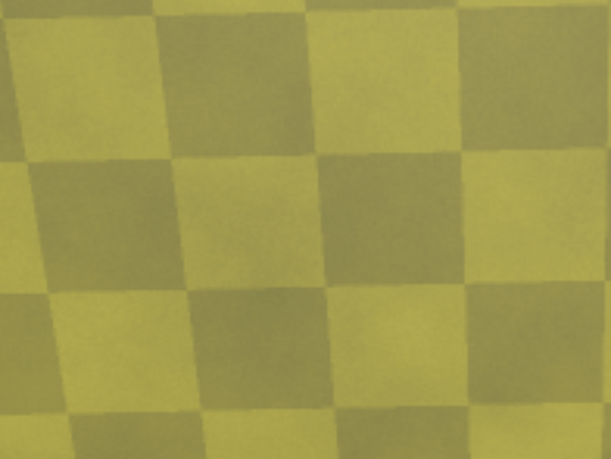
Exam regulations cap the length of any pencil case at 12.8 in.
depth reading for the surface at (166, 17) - 8.7 in
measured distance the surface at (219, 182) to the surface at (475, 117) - 1.9 in
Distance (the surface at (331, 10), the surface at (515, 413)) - 3.4 in
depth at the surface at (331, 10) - 8.6 in
